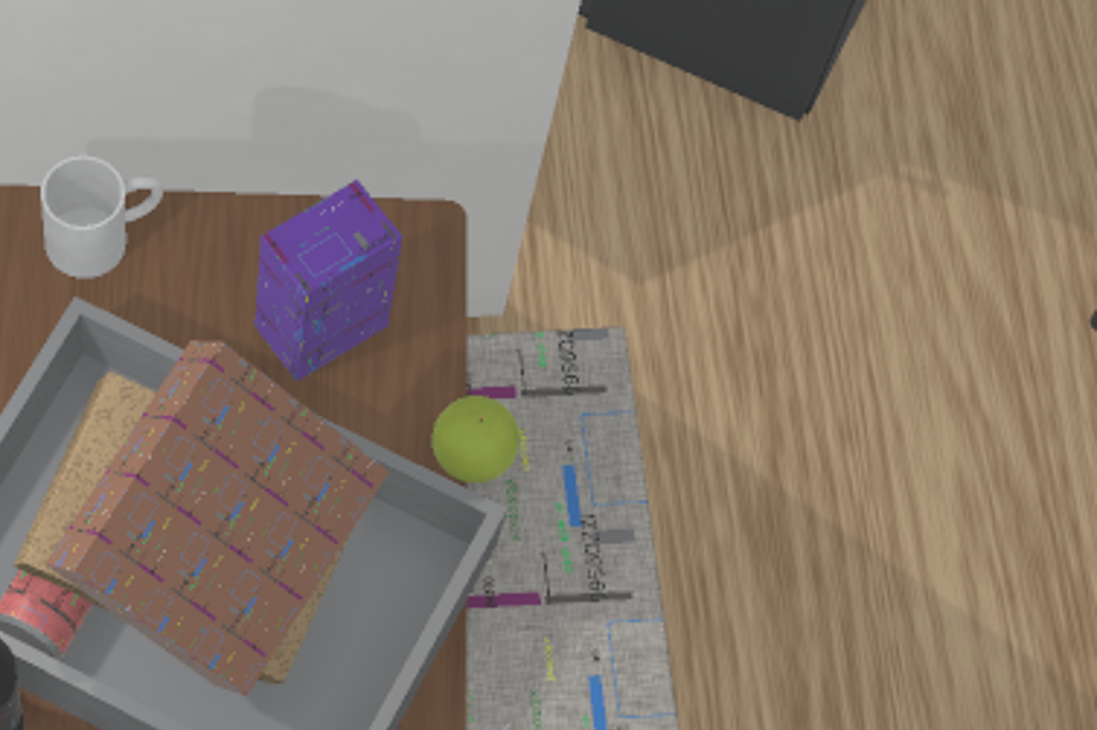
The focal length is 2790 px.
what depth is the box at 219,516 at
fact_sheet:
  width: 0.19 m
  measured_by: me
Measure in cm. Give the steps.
Physical span ≈ 19.0 cm (your figure)
Opposite edges: (119, 449), (319, 579)
Span in pixels = √((319 − 119)² + (579 − 449)²) = 239 px
Distance from the camera = focal length × physical span ÷ span in pixels = 2790 × 19.0 ÷ 239 = 221.8 cm
